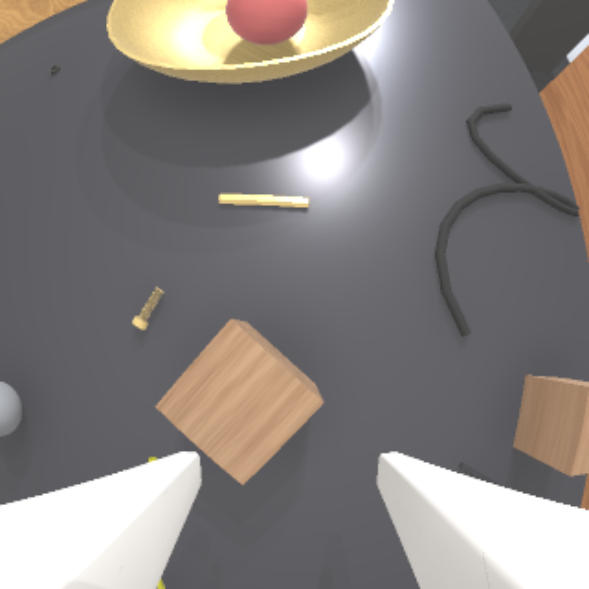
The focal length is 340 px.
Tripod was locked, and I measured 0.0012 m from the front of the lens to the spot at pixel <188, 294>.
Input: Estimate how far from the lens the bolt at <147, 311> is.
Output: ~0.188 m.
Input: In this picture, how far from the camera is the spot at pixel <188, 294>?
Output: 0.0012 m can't be right. It looks like about 0.196 m.
